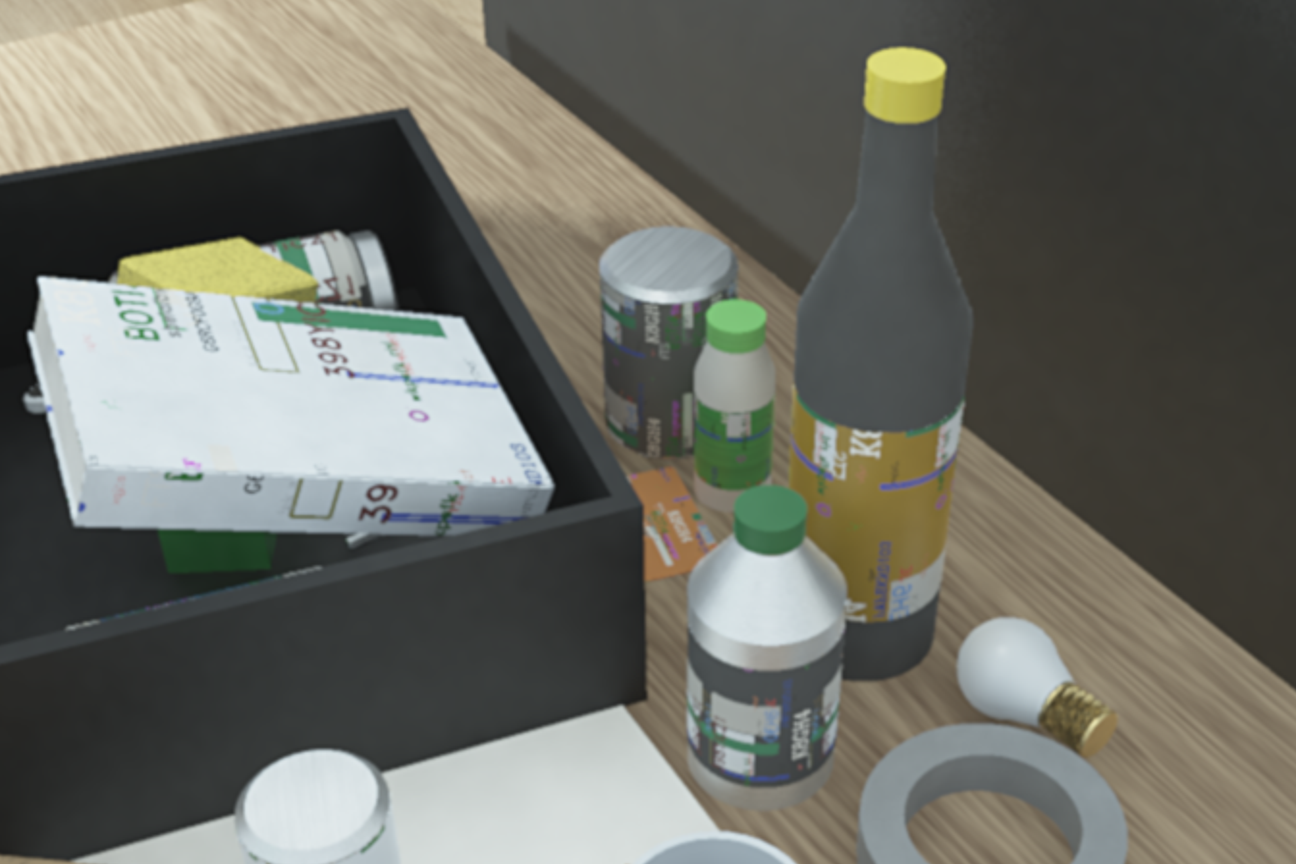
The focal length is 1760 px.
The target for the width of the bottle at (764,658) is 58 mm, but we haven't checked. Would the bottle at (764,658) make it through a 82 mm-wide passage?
Yes.

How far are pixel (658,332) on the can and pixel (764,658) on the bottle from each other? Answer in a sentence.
Pixel (658,332) on the can and pixel (764,658) on the bottle are 255 mm apart.

